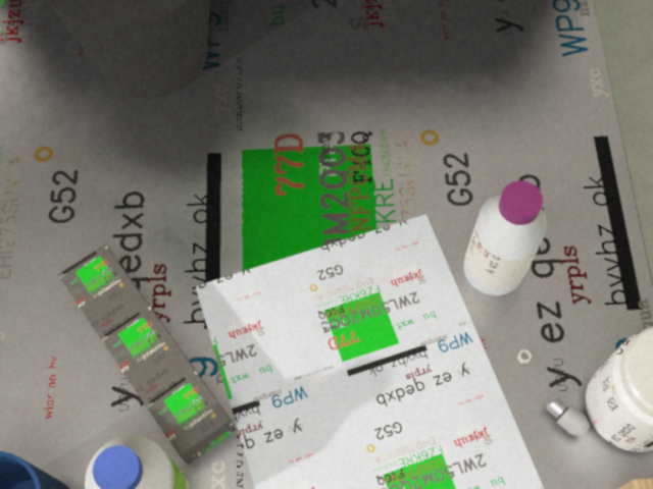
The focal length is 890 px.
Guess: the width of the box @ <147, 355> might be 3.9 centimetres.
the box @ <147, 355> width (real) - 4.6 centimetres
